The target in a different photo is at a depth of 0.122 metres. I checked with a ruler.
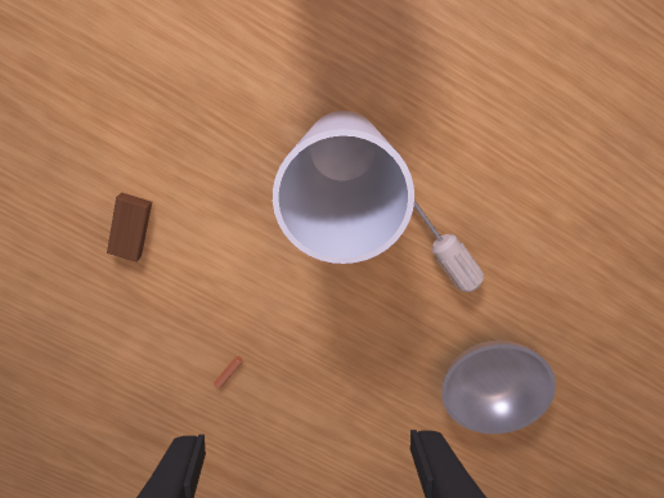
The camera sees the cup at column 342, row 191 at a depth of 0.349 metres.
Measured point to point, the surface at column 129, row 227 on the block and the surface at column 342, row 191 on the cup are 0.147 metres apart.
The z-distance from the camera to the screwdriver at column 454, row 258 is 0.368 metres.
